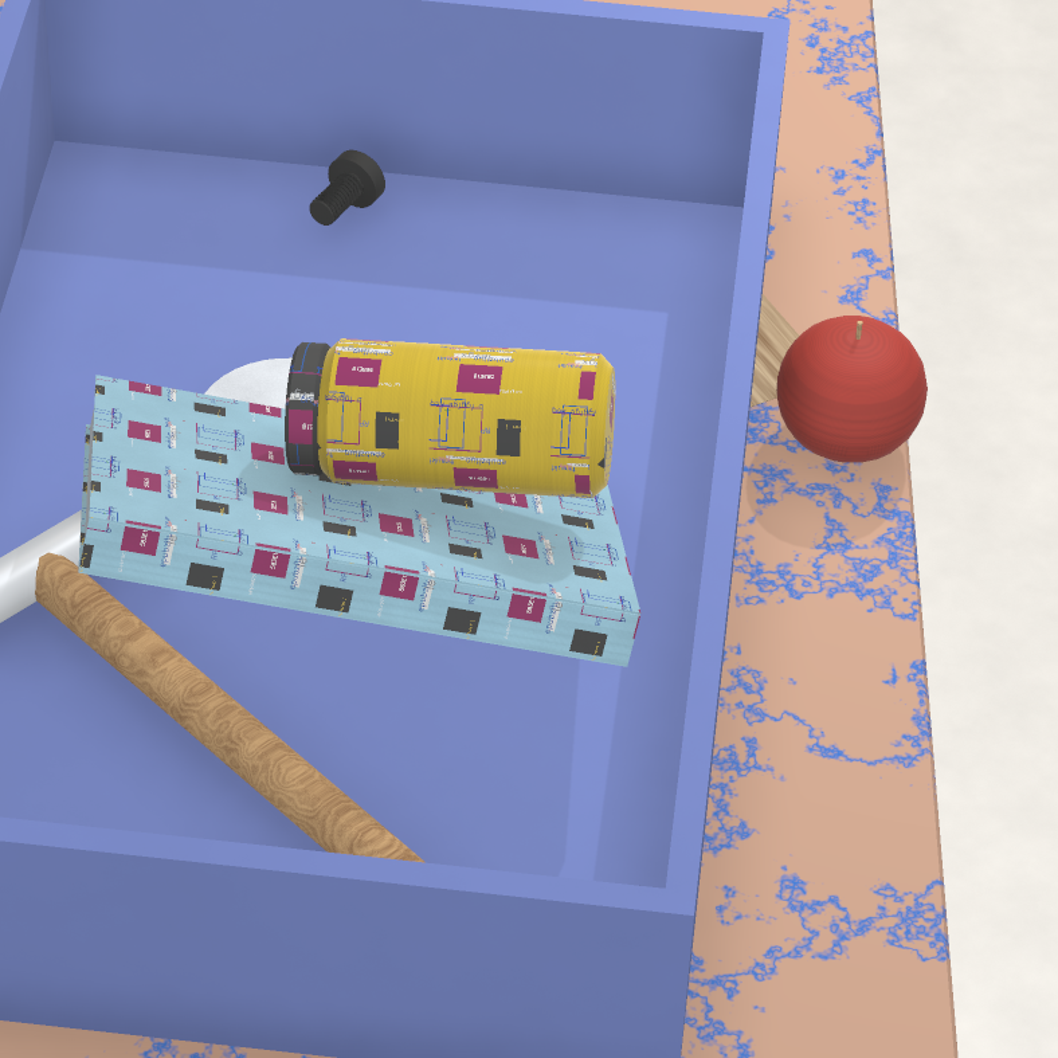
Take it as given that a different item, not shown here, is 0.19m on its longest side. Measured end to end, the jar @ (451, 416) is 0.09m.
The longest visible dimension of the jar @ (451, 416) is 0.09m.
